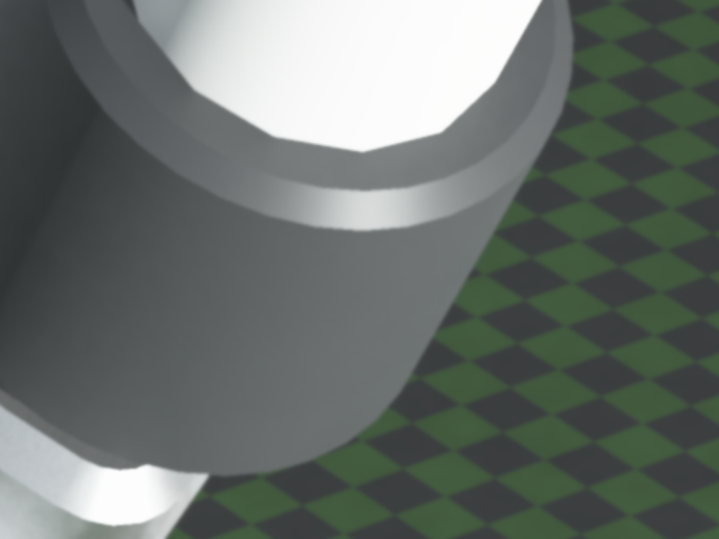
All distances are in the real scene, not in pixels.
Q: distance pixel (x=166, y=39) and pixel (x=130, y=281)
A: 30 mm
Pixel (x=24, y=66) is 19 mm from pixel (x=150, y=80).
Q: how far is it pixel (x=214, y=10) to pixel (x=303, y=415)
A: 62 mm
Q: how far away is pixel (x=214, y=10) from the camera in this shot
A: 888 mm
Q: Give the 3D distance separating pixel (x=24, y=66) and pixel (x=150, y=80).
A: 19 mm
